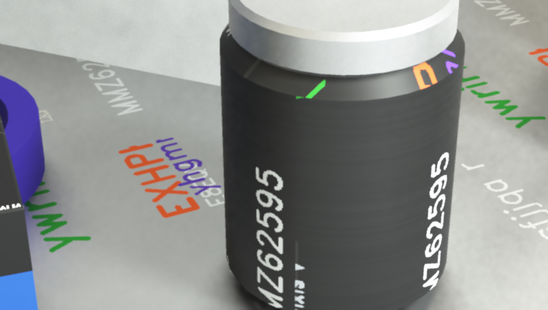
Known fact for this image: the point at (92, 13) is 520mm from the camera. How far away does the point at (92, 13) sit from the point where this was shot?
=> 520mm.
